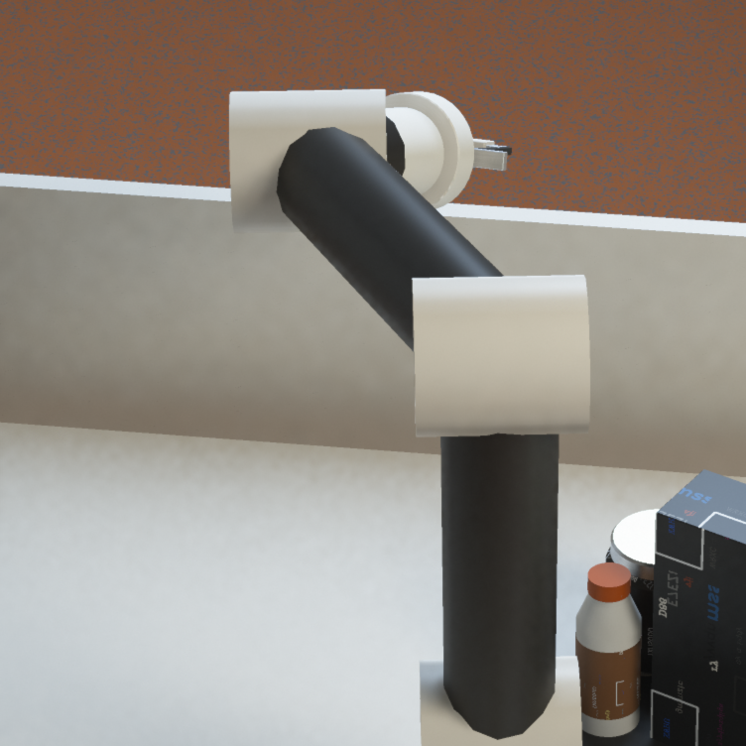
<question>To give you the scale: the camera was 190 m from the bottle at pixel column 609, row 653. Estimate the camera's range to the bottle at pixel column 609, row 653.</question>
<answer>190 m can't be right. It looks like about 2.7 m.</answer>
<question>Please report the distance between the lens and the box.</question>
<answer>2.64 m.</answer>
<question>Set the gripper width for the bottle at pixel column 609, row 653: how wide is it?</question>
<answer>0.04 m.</answer>
